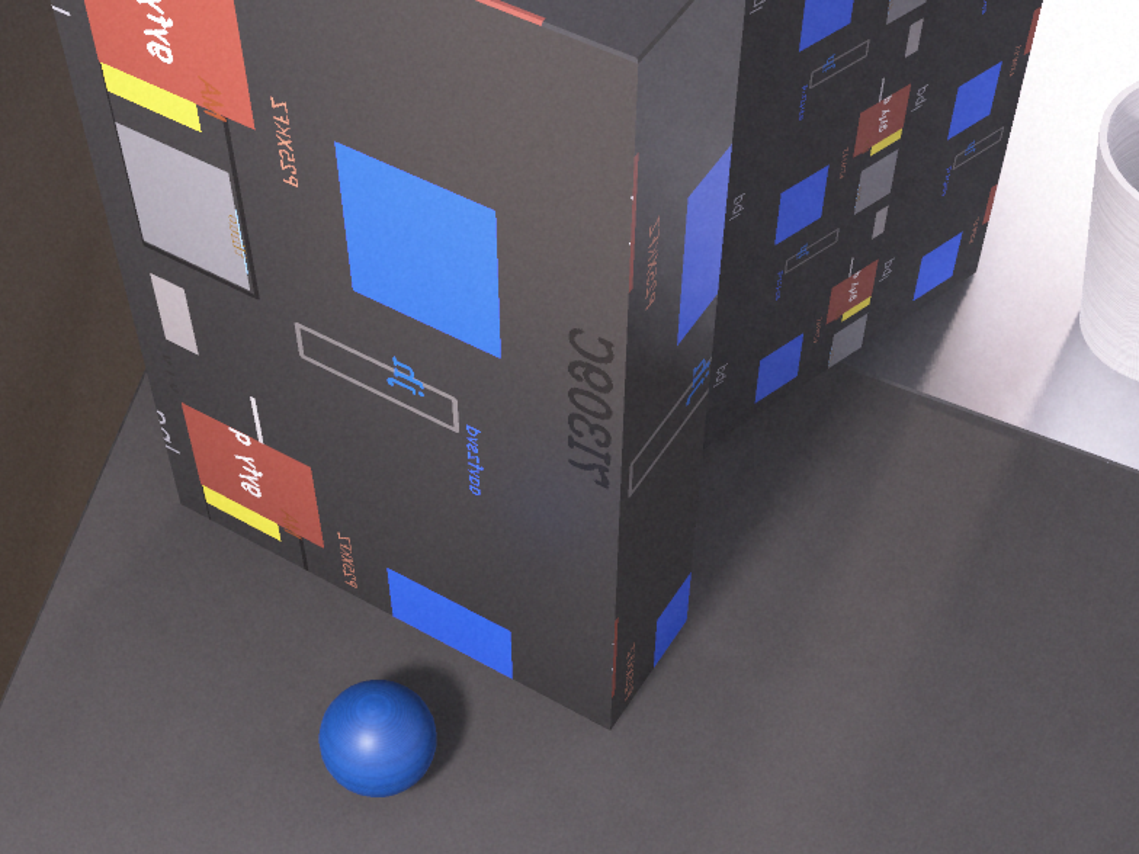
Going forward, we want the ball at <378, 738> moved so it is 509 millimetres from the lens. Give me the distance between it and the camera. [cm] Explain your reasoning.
Actual size ≈ 3.8 cm
Endpoints: (320, 738), (435, 738)
Apparent size = 435 − 320 = 115 px
Focal length ≈ 1930 px
Distance = focal length × actual size / apparent size = 1930 × 3.8 / 115 = 63.8 cm
